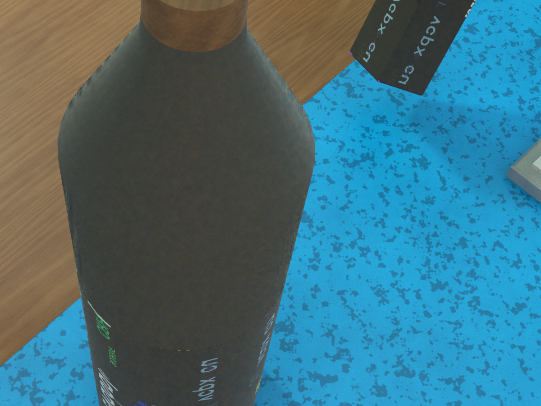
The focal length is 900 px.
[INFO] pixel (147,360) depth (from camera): 36.4 cm
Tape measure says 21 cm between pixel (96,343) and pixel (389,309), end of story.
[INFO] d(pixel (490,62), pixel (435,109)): 6.5 cm
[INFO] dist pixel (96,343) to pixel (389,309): 21 cm
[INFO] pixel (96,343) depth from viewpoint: 38.7 cm
